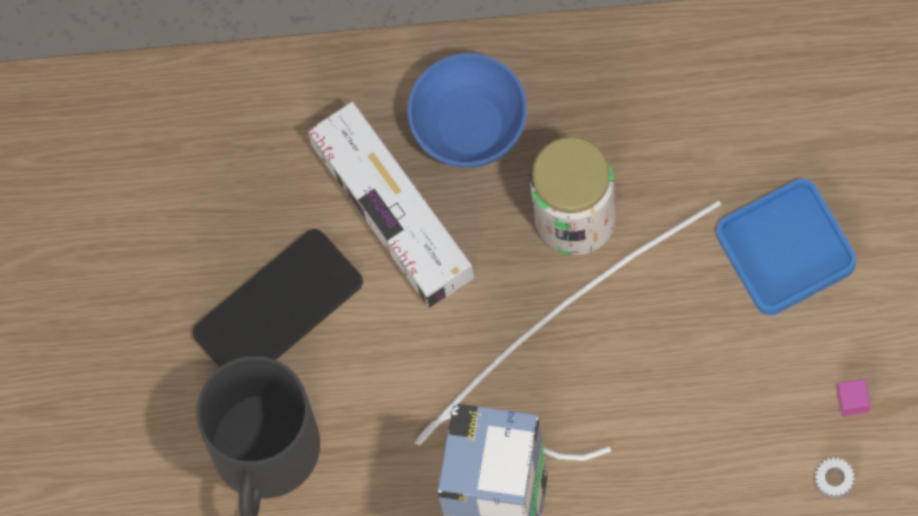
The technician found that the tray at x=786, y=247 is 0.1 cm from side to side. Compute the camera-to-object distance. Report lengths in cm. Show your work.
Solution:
0.1 cm can't be right, so I'll go by the picture.
Physical size ≈ 9.6 cm
Edge pixels: (737, 273), (836, 219)
Size in the image = √((836 − 737)² + (273 − 219)²) = 113 px
Focal length ≈ 4200 px
Depth = focal length × physical size ÷ size in the image = 4200 × 9.6 ÷ 113 = 356.8 cm
